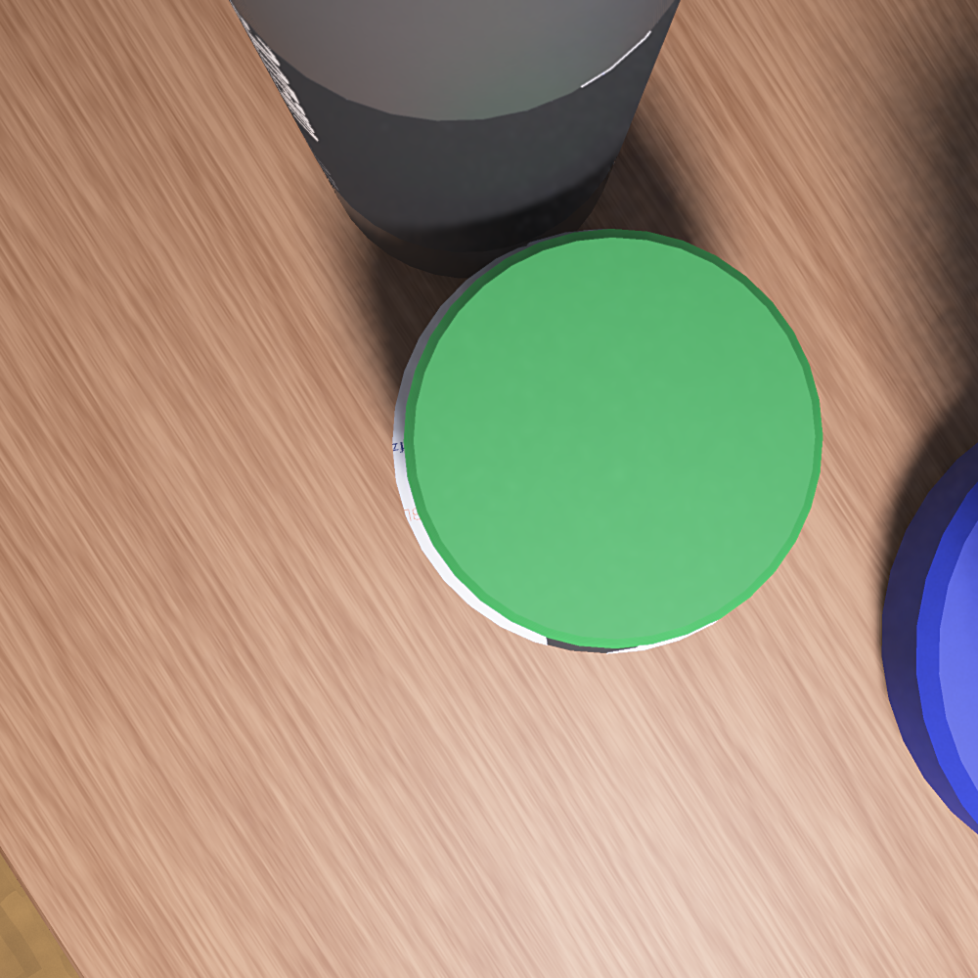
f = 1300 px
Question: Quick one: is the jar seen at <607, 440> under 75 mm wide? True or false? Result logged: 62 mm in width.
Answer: true

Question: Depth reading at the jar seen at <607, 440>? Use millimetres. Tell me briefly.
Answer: Depth: 180 mm.

